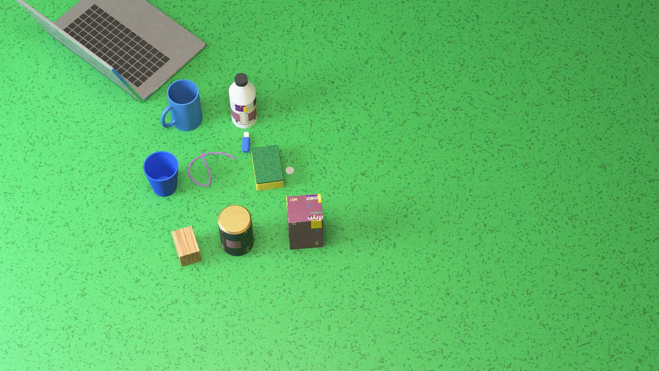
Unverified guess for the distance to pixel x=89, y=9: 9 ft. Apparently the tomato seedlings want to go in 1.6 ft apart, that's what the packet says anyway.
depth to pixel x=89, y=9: 10 ft.
